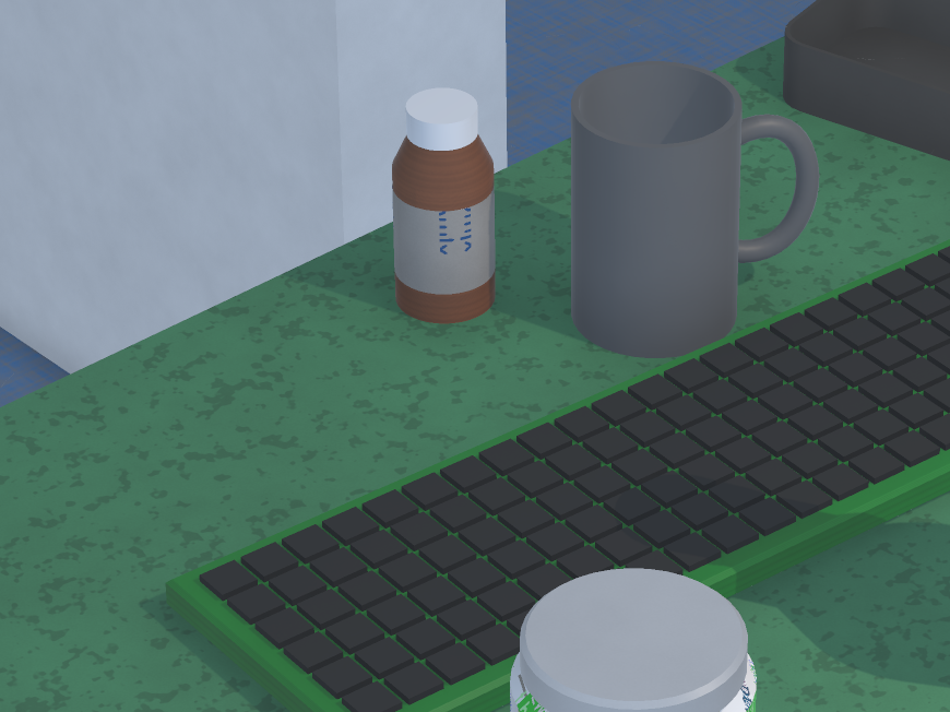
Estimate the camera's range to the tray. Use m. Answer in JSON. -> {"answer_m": 1.98}
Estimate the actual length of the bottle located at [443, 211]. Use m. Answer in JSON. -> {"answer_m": 0.1}
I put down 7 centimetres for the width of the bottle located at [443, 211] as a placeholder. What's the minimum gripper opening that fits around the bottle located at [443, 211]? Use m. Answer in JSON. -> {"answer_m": 0.04}
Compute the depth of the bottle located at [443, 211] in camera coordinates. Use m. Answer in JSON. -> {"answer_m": 1.76}
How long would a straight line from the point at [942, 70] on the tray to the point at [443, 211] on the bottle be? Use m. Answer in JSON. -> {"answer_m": 0.32}
